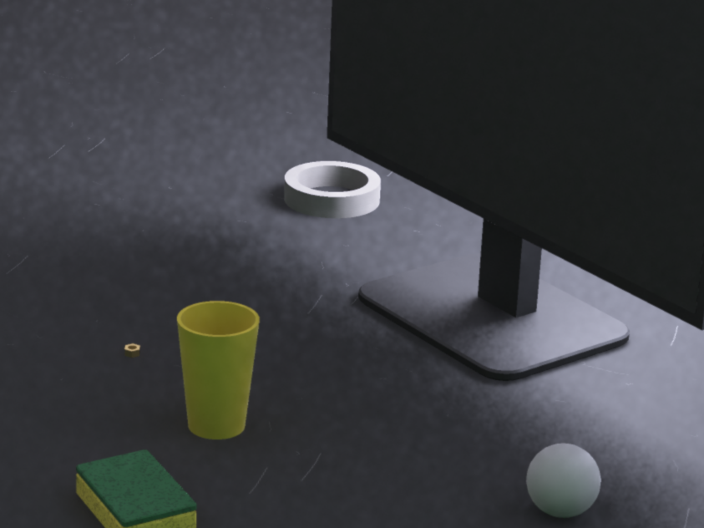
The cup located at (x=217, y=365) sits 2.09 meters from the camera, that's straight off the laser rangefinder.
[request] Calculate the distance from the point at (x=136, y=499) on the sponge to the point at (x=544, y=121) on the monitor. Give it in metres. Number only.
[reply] 0.65
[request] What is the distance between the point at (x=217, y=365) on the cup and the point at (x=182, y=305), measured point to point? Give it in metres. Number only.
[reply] 0.35
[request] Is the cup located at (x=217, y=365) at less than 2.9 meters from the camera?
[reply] yes
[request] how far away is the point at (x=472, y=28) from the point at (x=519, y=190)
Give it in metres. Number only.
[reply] 0.19
